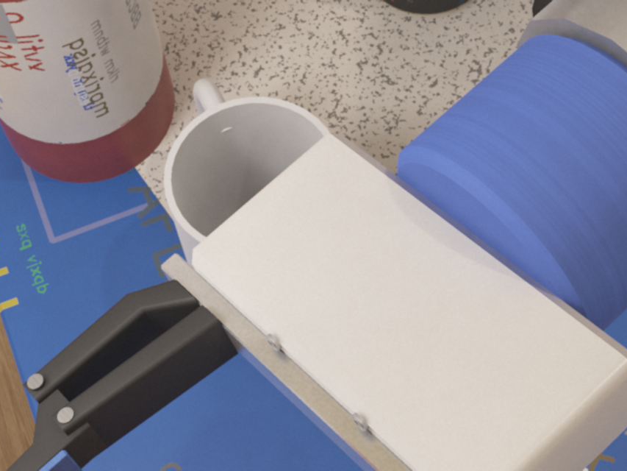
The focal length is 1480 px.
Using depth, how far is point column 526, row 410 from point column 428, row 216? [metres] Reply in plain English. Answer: It's about 0.063 metres.
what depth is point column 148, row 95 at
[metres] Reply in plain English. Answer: That's 0.703 metres.
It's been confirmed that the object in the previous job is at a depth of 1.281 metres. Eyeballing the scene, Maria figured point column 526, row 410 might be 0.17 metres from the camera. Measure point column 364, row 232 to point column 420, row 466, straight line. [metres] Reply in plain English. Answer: ~0.069 metres
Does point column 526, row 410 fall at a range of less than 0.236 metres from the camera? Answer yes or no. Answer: No.
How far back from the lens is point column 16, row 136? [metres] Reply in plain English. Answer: Estimated at 0.712 metres.
